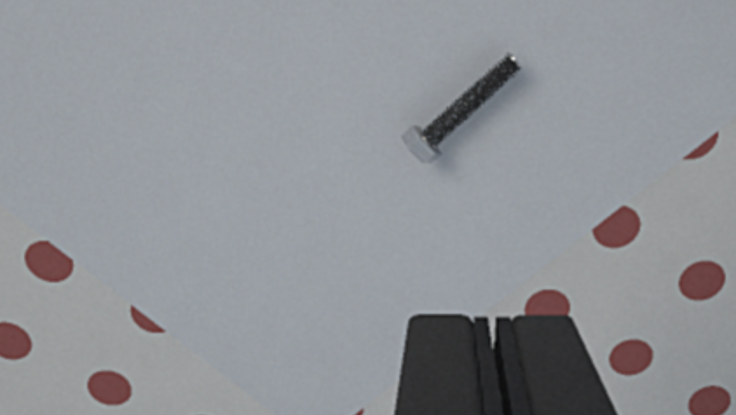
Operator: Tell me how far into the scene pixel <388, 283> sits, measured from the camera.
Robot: 26.4 centimetres
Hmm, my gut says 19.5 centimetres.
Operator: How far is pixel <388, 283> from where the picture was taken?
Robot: 26.4 centimetres
